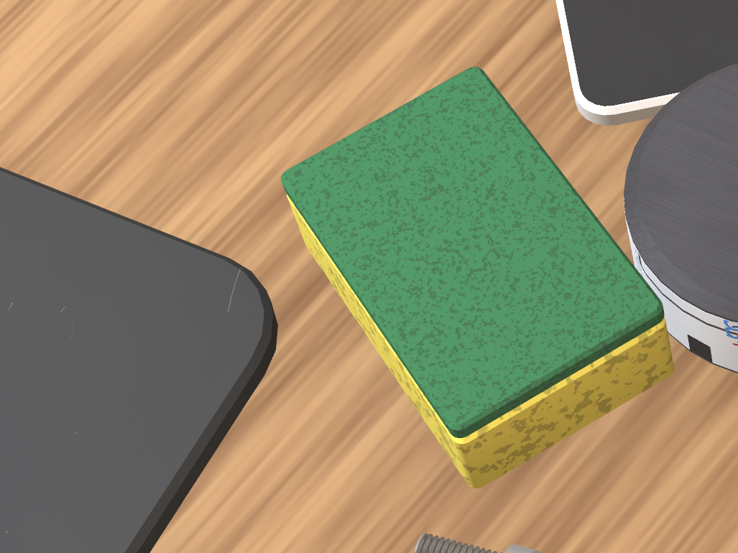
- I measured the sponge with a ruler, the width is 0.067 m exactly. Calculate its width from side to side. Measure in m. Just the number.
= 0.067
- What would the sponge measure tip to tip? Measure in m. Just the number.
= 0.101
